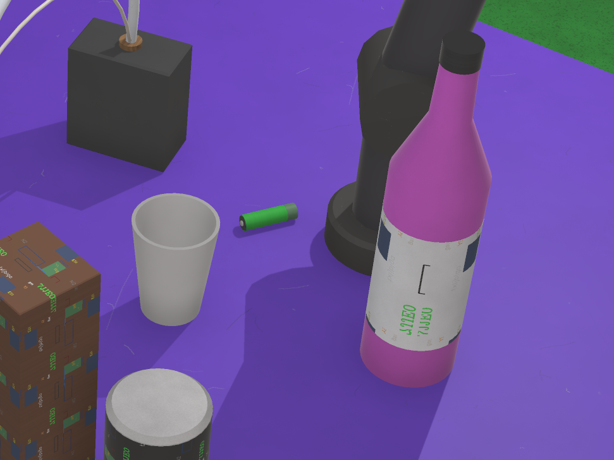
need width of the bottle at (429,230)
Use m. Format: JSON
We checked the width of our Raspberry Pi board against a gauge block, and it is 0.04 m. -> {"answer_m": 0.07}
